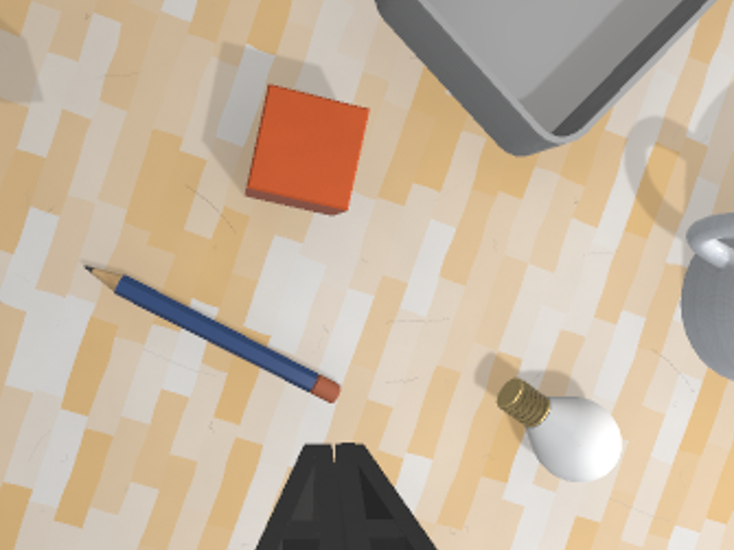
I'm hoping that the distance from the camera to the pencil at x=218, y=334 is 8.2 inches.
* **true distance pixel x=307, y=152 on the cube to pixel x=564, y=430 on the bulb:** 6.4 inches
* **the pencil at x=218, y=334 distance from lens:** 10.9 inches
